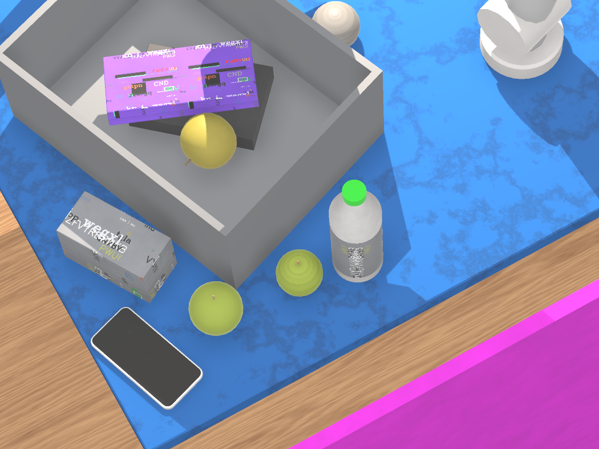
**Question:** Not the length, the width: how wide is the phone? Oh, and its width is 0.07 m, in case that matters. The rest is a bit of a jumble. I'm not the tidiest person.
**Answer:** 0.07 m

